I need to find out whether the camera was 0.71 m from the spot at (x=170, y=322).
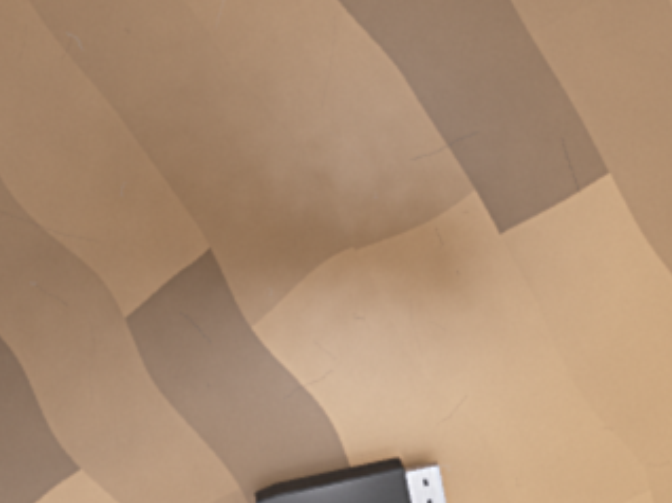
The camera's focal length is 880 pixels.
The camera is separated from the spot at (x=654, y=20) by 0.22 m.
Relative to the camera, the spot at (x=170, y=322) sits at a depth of 0.22 m.
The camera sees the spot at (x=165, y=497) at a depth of 0.23 m.
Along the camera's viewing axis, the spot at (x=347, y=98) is 0.21 m out.
